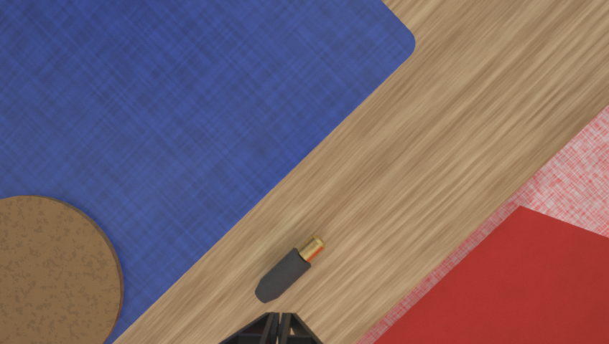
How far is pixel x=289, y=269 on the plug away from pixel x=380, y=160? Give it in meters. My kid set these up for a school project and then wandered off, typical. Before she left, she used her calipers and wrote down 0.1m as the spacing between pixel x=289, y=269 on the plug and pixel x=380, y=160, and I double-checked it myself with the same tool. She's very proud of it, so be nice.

0.1m

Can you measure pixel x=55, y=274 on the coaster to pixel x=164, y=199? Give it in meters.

0.1m

